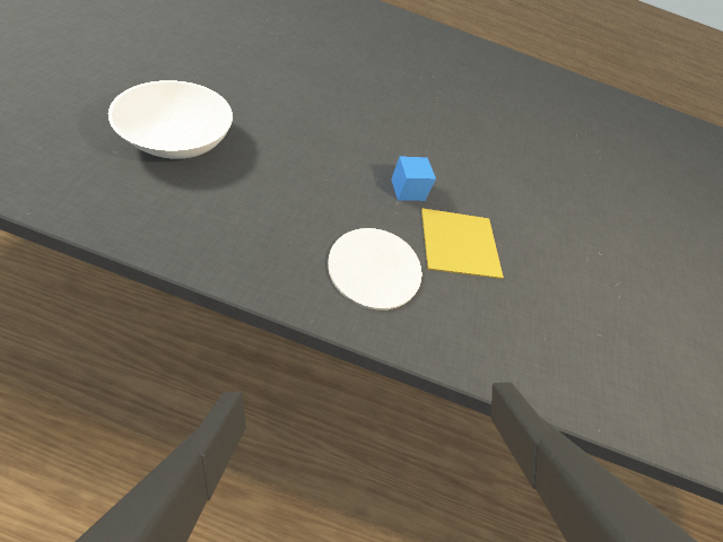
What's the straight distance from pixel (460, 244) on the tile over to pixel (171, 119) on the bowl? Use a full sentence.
Measured in 3D, the distance from pixel (460, 244) on the tile to pixel (171, 119) on the bowl is 35.5 centimeters.
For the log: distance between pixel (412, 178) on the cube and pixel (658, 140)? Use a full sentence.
The Euclidean distance from pixel (412, 178) on the cube to pixel (658, 140) measures 52.9 centimeters.
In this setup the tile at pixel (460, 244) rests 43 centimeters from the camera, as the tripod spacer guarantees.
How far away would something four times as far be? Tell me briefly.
It works out to 172 centimeters.
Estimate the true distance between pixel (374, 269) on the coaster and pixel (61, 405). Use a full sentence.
The Euclidean distance from pixel (374, 269) on the coaster to pixel (61, 405) measures 90.7 centimeters.
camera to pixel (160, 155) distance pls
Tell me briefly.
Along the camera's viewing axis, pixel (160, 155) is 38.6 centimeters out.
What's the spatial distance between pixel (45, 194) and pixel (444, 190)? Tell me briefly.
Between pixel (45, 194) and pixel (444, 190), the distance is 44.1 centimeters.
